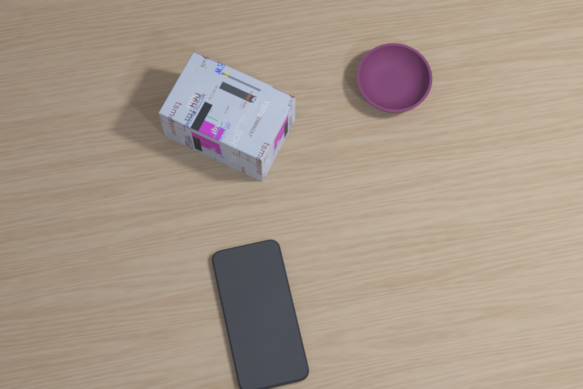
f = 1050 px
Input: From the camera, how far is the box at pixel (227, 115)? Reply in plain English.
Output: The distance between the lens and the box at pixel (227, 115) is 107 centimetres.
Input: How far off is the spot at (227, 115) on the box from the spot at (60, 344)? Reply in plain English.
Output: Straight-line distance, the spot at (227, 115) on the box to the spot at (60, 344): 28.6 centimetres.
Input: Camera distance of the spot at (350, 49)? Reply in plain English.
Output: The distance between the lens and the spot at (350, 49) is 116.9 centimetres.
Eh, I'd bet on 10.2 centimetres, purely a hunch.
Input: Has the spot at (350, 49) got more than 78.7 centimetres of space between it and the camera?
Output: yes
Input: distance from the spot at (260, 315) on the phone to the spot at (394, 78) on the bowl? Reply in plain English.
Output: The straight-line distance between the spot at (260, 315) on the phone and the spot at (394, 78) on the bowl is 30.3 centimetres.
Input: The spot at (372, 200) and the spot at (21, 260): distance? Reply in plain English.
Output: The segment joining the spot at (372, 200) and the spot at (21, 260) has a length of 37.2 centimetres.
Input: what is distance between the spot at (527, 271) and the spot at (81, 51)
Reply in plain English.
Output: The straight-line distance between the spot at (527, 271) and the spot at (81, 51) is 53.9 centimetres.
